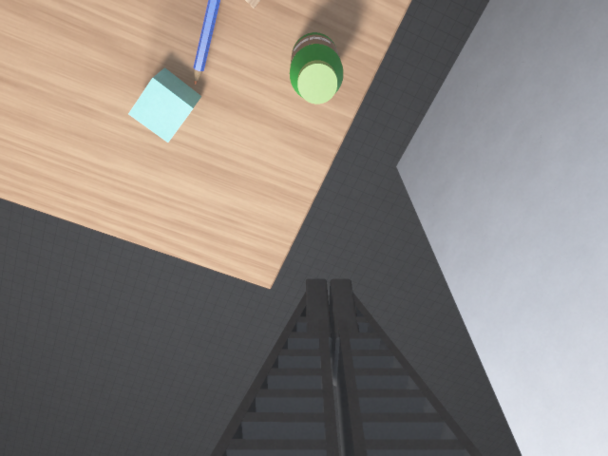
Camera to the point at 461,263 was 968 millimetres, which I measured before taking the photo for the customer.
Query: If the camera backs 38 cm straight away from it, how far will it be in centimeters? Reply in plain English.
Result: That comes to 134.8 cm.
